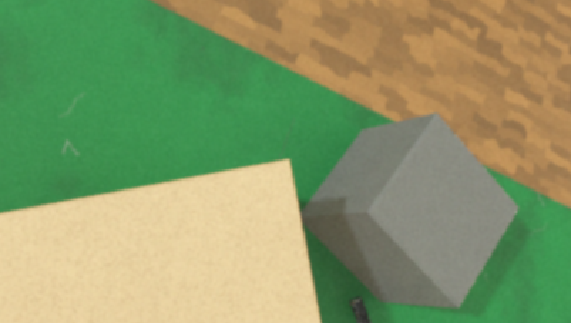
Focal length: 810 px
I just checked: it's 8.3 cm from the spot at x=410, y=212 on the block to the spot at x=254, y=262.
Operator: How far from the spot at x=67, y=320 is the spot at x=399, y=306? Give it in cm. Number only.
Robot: 18.1
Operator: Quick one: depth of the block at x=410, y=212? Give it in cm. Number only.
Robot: 29.7
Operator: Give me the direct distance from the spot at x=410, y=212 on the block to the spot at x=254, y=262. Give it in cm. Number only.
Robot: 8.3
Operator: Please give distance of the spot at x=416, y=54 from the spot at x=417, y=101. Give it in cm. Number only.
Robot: 9.2
